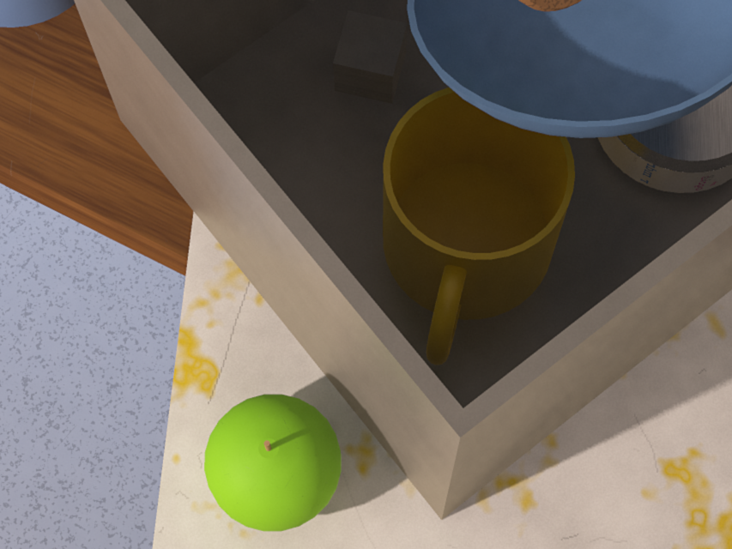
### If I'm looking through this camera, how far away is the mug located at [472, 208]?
72.9 cm

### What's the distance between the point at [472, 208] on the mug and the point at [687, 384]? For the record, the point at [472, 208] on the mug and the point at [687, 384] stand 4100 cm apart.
4100 cm can't be right. It looks like about 13.4 cm.

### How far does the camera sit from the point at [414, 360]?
53.4 cm

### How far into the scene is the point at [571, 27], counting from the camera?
67.6 cm

